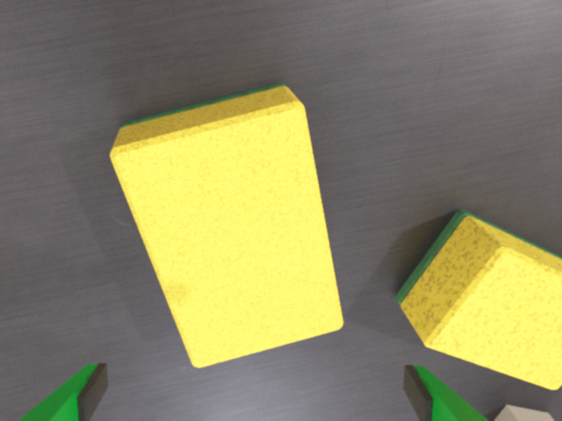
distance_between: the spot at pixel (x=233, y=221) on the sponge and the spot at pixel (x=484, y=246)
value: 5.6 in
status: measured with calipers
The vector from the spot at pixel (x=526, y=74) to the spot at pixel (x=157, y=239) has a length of 8.5 in.
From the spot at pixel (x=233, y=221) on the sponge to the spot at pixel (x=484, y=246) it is 5.6 in.
